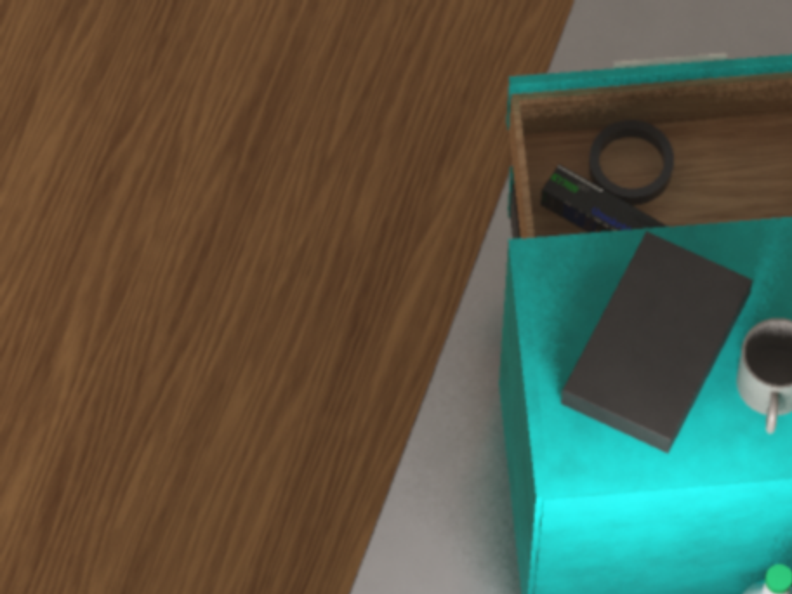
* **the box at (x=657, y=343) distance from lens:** 5.22 meters.
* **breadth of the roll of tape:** 0.1 meters.
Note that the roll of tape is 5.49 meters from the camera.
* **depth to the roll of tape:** 5.49 meters.
